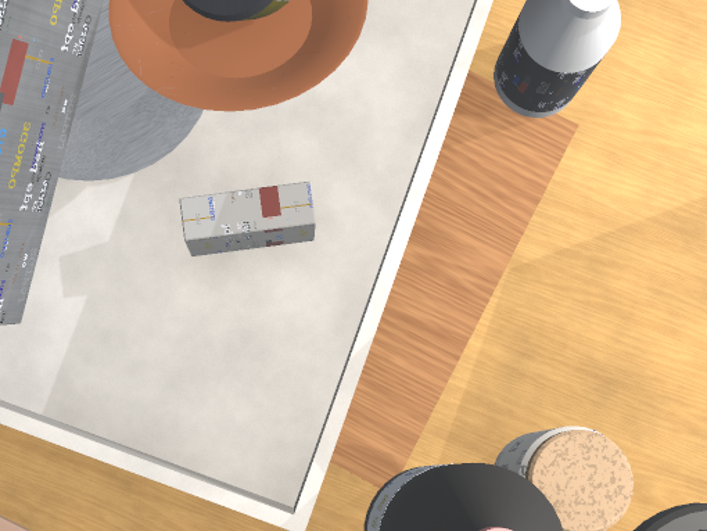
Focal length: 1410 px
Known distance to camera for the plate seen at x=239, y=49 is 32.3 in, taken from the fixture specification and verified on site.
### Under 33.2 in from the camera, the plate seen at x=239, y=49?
yes

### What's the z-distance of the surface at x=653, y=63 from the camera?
That's 36.9 in.

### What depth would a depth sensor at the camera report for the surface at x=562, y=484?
The camera is 30.1 in from the surface at x=562, y=484.

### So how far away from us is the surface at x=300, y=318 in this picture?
It's 35.5 in away.

